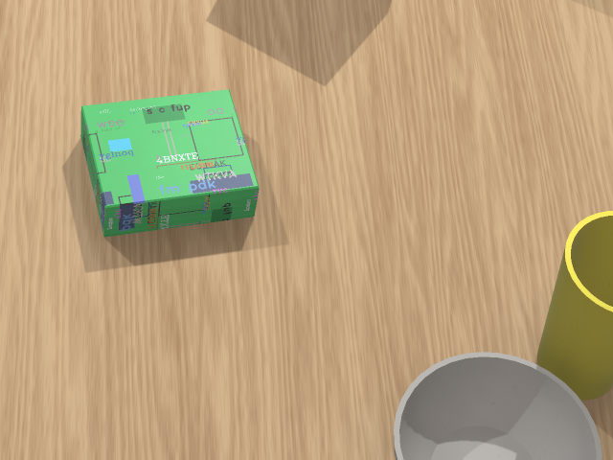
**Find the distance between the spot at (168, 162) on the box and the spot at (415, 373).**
Just about 18.2 cm.

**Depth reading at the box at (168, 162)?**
89.8 cm from the camera.

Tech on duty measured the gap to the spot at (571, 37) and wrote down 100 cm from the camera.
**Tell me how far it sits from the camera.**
The depth is 100 cm.

